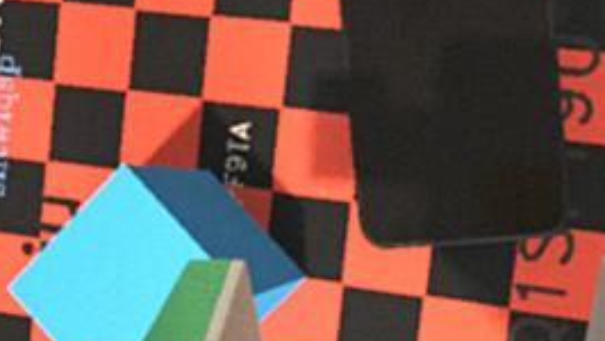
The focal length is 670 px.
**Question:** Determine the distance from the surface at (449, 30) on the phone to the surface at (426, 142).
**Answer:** 3.6cm

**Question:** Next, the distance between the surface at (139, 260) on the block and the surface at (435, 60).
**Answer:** 10.7cm

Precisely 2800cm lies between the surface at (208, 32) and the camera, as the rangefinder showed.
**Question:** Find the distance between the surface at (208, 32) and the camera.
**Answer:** Roughly 24.8cm. The 2800cm figure must have the wrong number or unit.

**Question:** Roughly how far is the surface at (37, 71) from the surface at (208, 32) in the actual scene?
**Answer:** 6.7cm

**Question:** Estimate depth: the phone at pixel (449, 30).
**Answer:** 21.2cm

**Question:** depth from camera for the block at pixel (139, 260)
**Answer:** 19.5cm

